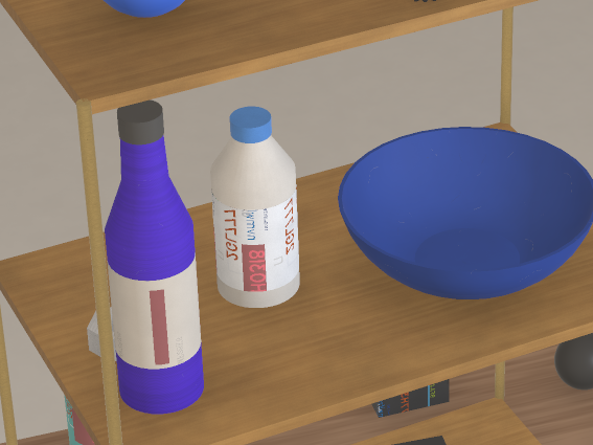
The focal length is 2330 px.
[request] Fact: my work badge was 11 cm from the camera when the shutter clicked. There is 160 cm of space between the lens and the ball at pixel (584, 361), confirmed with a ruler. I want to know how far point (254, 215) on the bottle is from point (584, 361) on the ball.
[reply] 39 cm
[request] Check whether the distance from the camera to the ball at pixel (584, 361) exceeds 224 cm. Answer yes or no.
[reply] no
